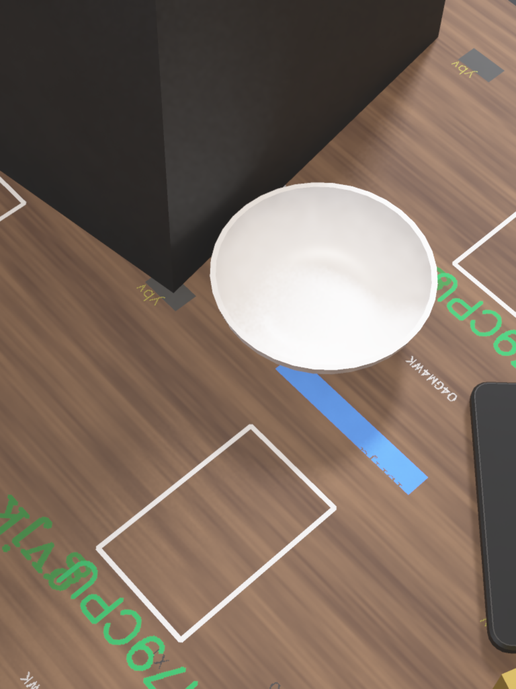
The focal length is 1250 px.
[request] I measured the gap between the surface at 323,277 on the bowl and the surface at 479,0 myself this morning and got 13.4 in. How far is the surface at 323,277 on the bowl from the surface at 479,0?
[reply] 13.4 in.
